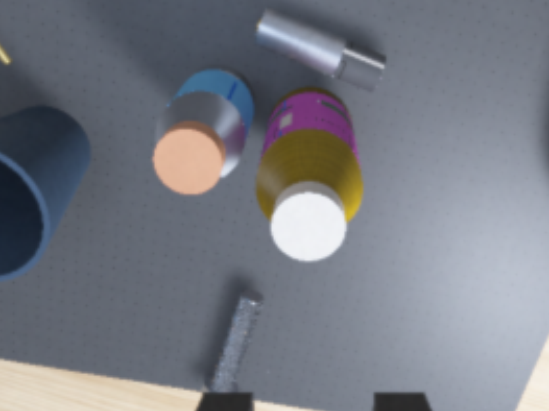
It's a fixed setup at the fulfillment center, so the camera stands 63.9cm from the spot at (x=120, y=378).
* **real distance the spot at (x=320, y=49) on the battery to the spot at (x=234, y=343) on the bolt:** 26.3cm
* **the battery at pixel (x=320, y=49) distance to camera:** 48.2cm
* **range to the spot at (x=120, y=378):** 63.9cm
